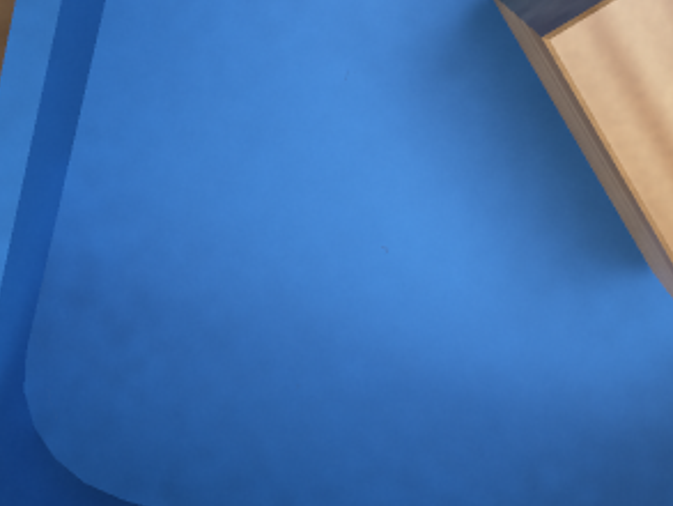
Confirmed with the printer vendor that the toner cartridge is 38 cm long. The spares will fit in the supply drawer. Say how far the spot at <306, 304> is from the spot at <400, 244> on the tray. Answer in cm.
approx 1.2 centimeters

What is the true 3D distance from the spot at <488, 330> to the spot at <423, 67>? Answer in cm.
Roughly 2.9 centimeters.

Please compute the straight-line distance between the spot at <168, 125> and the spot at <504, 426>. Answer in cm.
My estimate is 4.9 centimeters.

